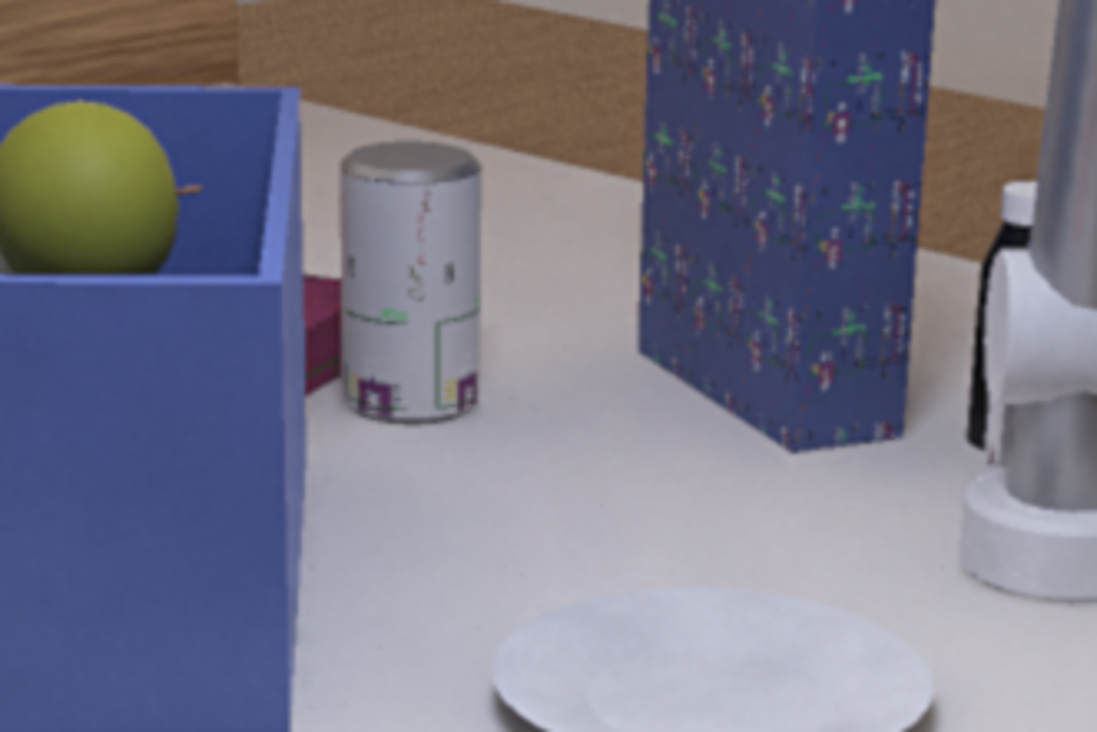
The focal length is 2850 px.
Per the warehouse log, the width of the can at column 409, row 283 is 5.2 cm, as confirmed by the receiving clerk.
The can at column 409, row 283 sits 108.4 cm from the camera.
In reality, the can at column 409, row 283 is 5.2 cm wide.
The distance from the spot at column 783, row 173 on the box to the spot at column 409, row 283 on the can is 14.7 cm.
